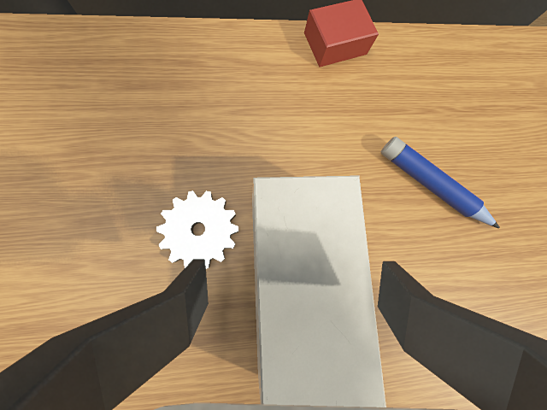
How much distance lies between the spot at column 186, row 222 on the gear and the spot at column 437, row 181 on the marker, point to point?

180 millimetres

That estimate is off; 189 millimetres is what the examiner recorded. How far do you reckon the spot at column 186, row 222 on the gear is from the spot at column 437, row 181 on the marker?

189 millimetres

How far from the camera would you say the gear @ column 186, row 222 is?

179 millimetres

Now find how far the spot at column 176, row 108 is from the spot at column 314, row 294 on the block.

173 millimetres

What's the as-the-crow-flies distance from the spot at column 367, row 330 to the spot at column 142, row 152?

191 millimetres

